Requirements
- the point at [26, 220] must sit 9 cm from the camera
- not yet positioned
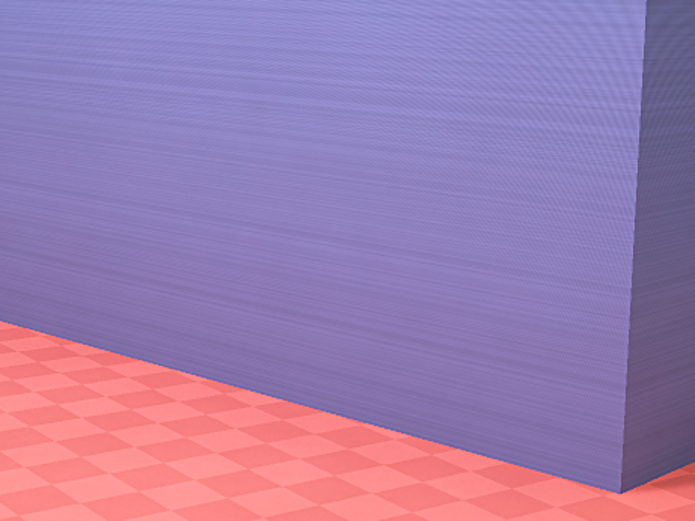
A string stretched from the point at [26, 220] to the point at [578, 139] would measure 28 cm.
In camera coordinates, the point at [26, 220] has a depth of 66 cm.
